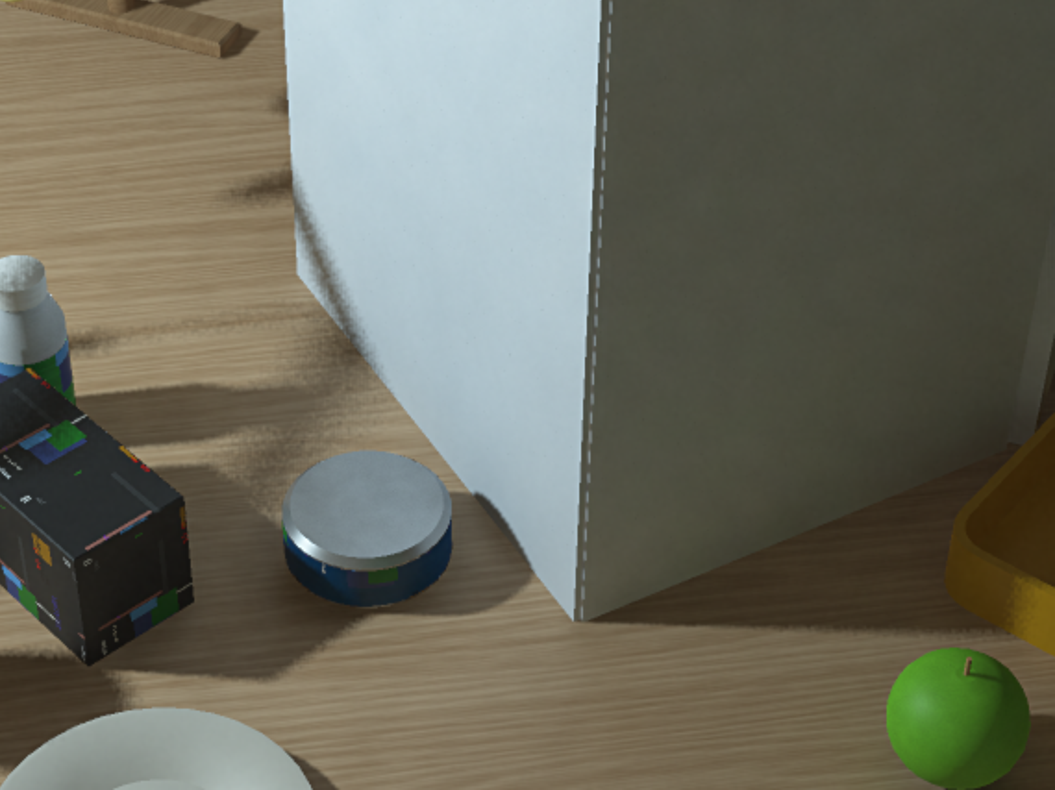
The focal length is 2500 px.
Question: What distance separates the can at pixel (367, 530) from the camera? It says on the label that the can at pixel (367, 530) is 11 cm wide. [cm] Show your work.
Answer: Real size ~ 11.0 cm (given)
Opposite edges: (284, 530), (450, 530)
Size in pixels = 450 - 284 = 166 px
Depth = focal length * real size / size in pixels = 2500 * 11.0 / 166 = 165.7 cm
